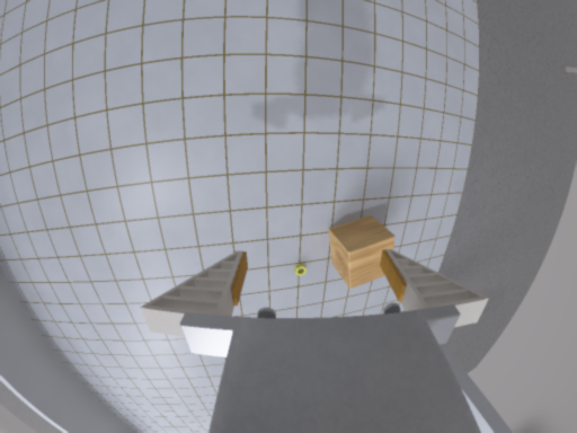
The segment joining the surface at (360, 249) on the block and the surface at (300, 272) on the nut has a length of 9 centimeters.
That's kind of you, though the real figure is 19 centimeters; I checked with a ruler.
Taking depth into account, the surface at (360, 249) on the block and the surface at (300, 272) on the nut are 19 centimeters apart.
